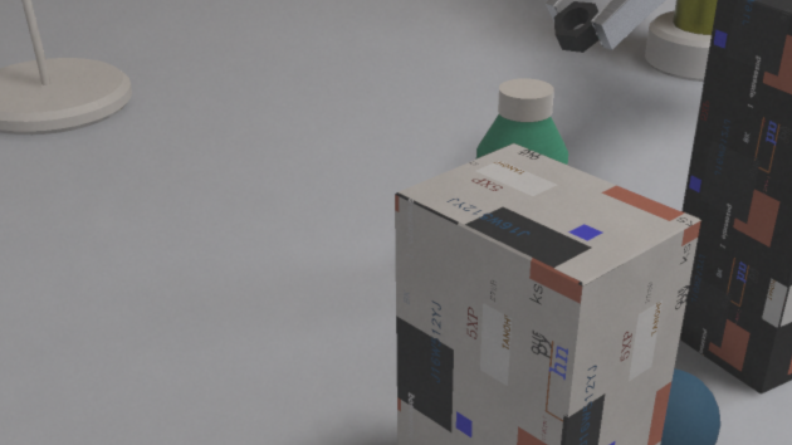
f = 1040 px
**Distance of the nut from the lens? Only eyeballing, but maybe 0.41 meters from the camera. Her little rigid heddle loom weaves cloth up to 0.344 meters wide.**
around 0.627 meters

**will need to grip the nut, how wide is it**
around 0.023 meters

